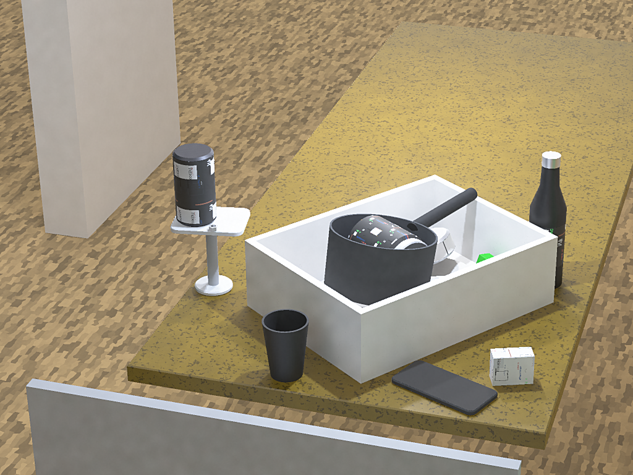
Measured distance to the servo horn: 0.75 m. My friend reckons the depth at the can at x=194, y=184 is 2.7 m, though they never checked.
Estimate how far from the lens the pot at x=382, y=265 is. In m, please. 2.35 m
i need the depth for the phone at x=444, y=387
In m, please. 2.3 m
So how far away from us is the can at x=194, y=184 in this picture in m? 2.48 m
